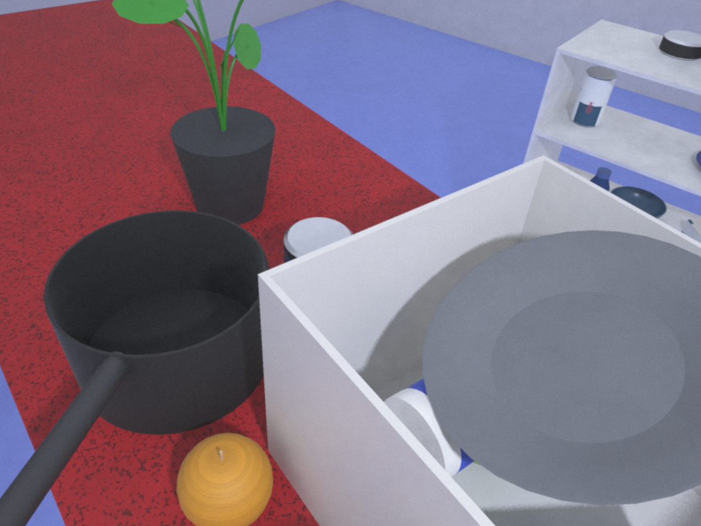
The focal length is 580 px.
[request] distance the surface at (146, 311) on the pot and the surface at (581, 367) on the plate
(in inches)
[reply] 18.2 inches
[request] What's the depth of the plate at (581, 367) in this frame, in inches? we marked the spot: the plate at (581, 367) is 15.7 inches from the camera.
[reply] 15.7 inches
